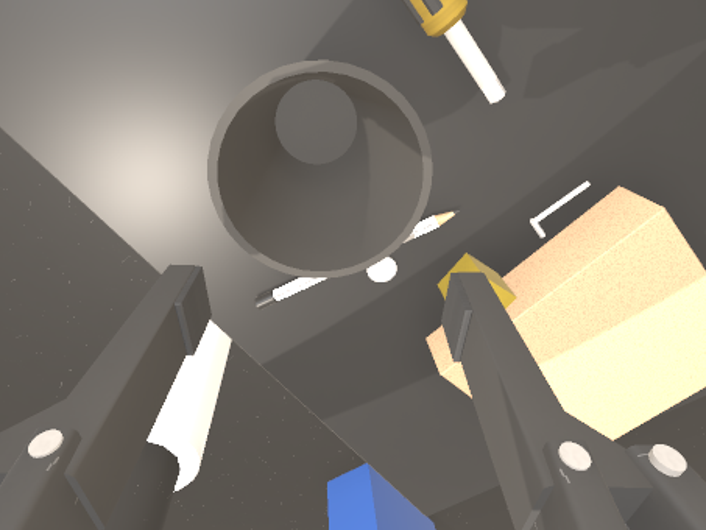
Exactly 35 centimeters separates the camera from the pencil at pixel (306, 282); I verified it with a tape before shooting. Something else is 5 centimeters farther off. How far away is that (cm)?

40 centimeters

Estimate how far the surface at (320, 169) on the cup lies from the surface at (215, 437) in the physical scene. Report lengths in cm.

169.3 centimeters

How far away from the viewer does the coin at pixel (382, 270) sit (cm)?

36.2 centimeters

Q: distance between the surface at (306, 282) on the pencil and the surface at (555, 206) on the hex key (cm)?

22.5 centimeters

